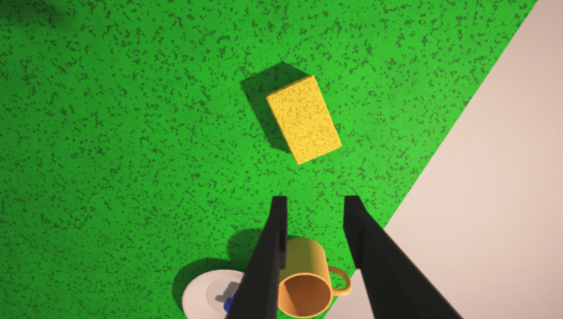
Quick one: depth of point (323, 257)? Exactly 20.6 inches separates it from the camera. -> 20.6 inches
